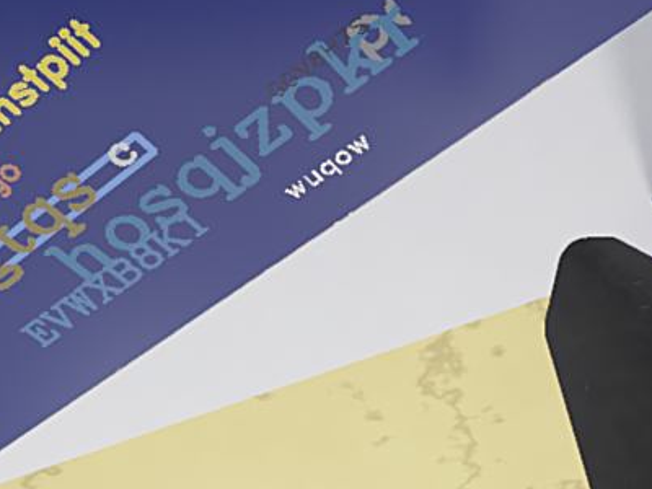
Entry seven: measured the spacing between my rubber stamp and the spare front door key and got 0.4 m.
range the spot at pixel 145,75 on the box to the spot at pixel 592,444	0.07 m
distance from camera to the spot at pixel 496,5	0.133 m
